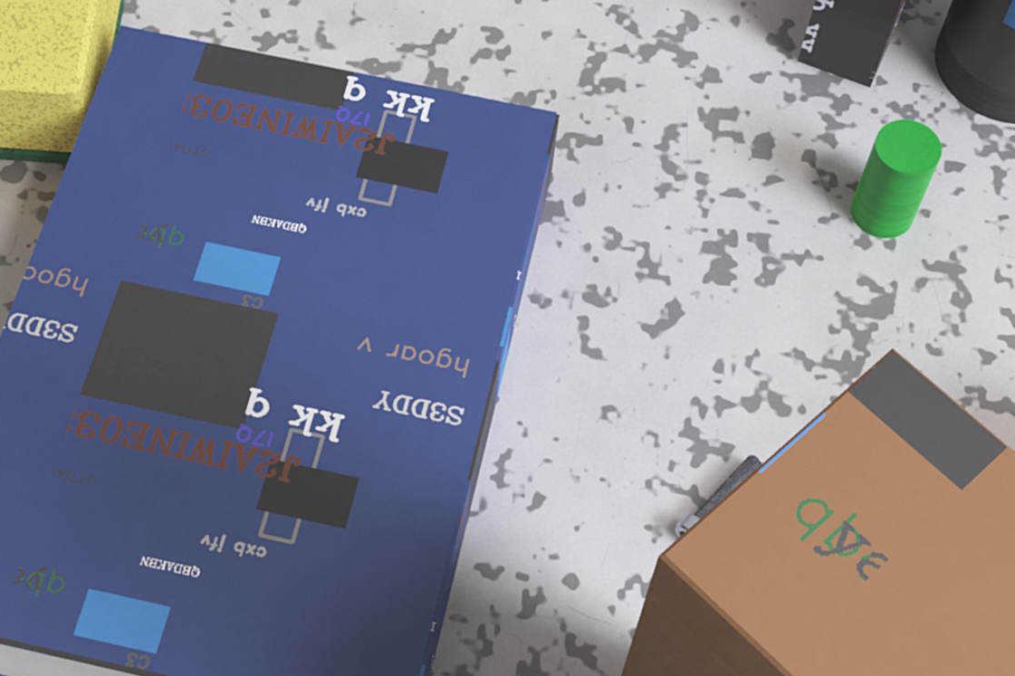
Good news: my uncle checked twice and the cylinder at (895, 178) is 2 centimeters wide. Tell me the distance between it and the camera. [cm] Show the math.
Real span ≈ 2.0 cm (from the question)
Edges: (865, 166), (925, 191)
Span in pixels = √((925 - 865)² + (191 - 166)²) = 65 px
Focal length ≈ 1980 px
Depth = focal length × real span / span in pixels = 1980 × 2.0 / 65 = 60.9 cm
